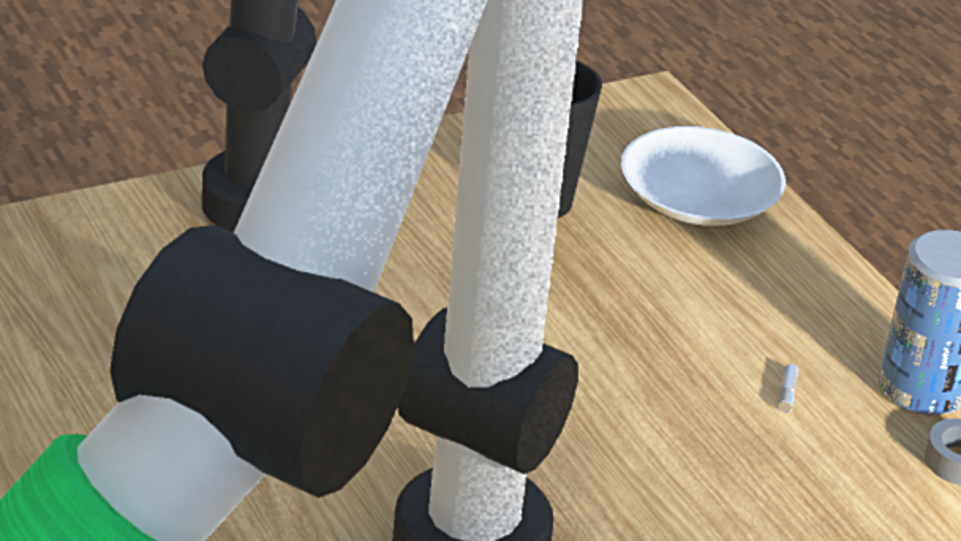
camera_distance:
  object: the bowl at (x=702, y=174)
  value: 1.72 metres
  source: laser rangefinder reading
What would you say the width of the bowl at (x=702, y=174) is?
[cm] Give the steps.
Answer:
Depth = 172.0 cm (from the question)
Edges: (621, 164), (784, 188)
Size in pixels = √((784 - 621)² + (188 - 164)²) = 165 px
Focal length ≈ 2140 px
Actual size = depth × size in pixels / focal length = 172.0 × 165 / 2140 = 13.3 cm
